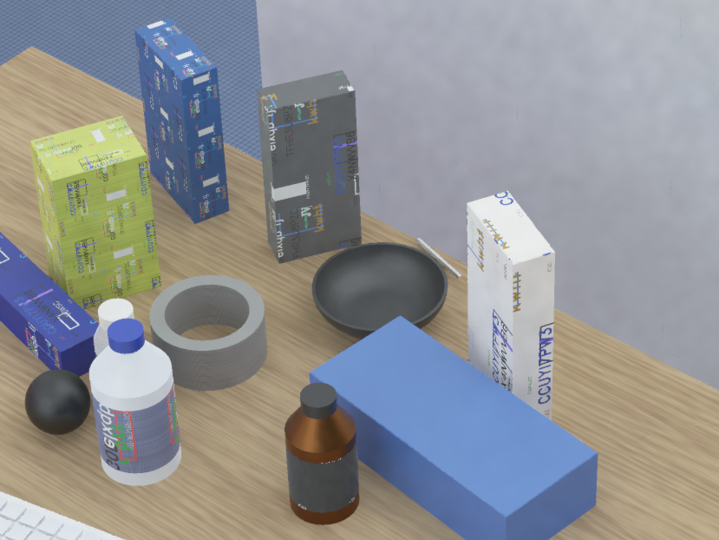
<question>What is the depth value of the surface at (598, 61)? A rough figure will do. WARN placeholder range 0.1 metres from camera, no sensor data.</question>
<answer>2.6 metres</answer>
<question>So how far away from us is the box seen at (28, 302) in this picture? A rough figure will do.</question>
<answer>2.3 metres</answer>
